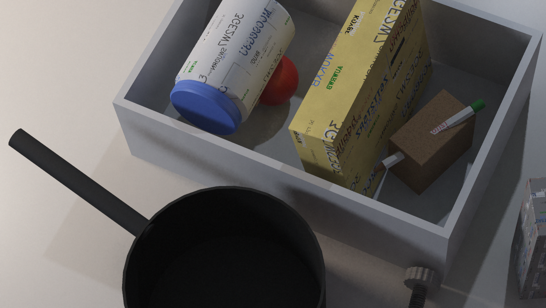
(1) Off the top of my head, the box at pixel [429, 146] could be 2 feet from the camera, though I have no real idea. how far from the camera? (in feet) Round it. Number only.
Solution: 4
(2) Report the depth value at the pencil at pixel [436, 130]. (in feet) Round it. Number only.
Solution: 4
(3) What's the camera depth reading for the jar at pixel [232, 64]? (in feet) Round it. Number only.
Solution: 4
